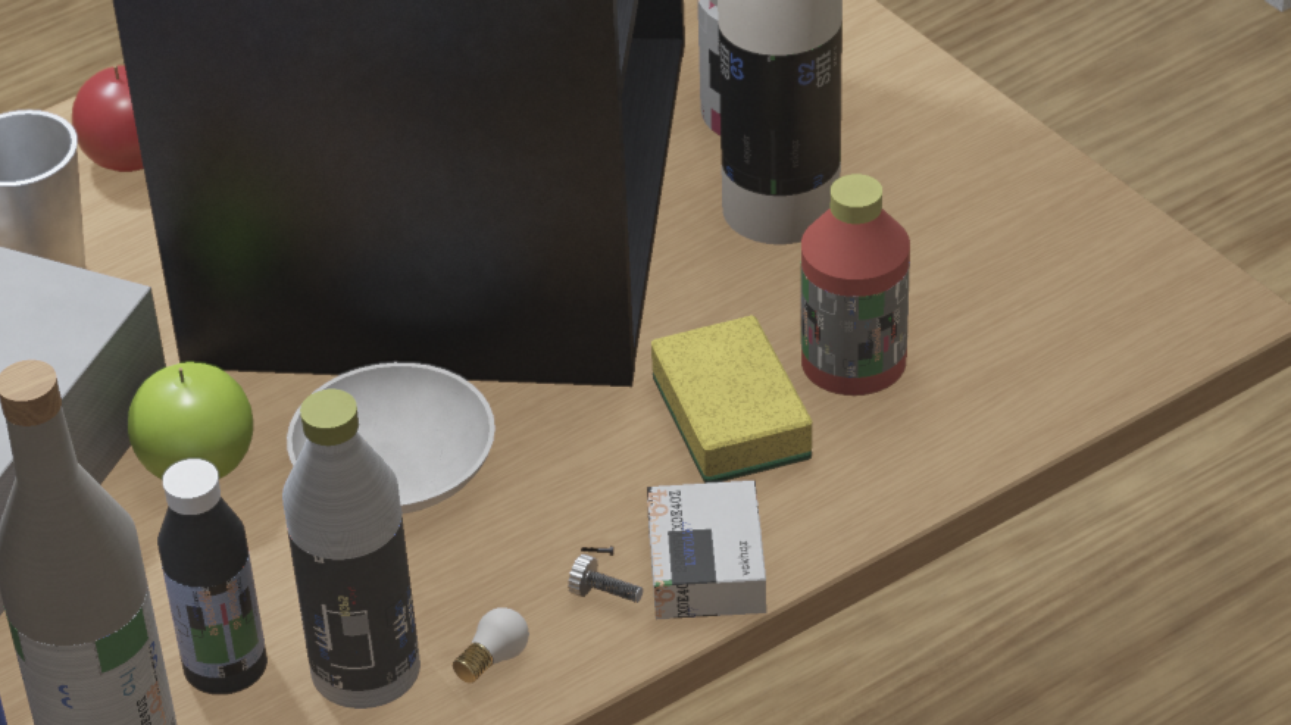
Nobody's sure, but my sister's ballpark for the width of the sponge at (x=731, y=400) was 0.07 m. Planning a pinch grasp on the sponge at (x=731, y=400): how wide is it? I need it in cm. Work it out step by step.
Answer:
Depth ≈ 189.9 cm
Opposite edges: (676, 427), (786, 373)
Span in pixels = √((786 - 676)² + (427 - 373)²) = 123 px
Focal length ≈ 3180 px
True span = depth · span in pixels / focal length = 189.9 · 123 / 3180 = 7.3 cm
